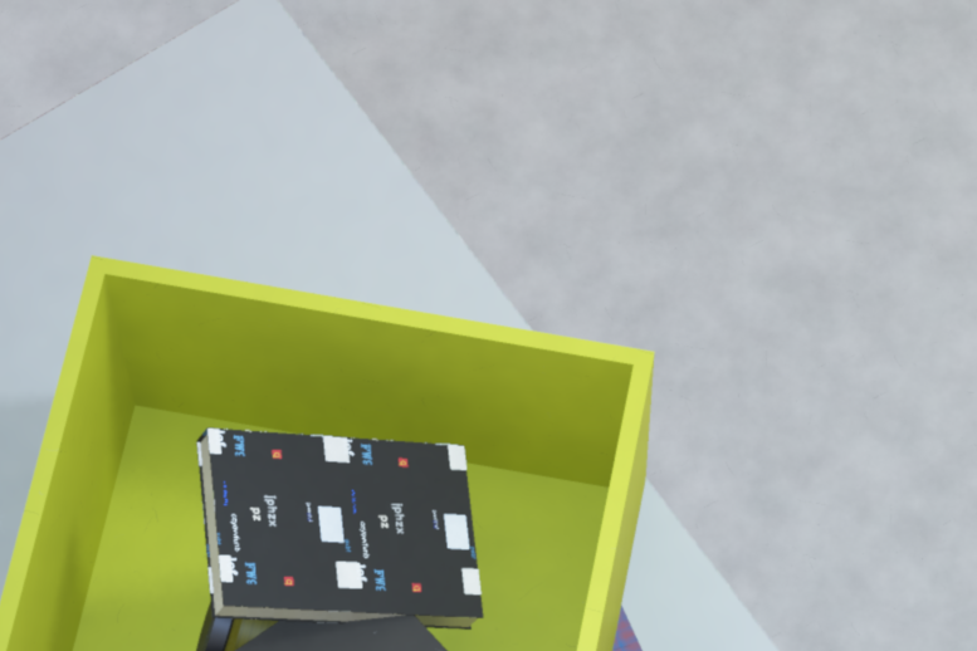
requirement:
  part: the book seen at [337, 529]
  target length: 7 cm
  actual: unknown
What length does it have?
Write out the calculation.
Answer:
Depth ≈ 259.1 cm
Endpoints: (204, 522), (473, 535)
Span in pixels = √((473 − 204)² + (535 − 522)²) = 269 px
Focal length ≈ 3760 px
Actual span = depth × span in pixels ÷ focal length = 259.1 × 269 ÷ 3760 = 18.5 cm
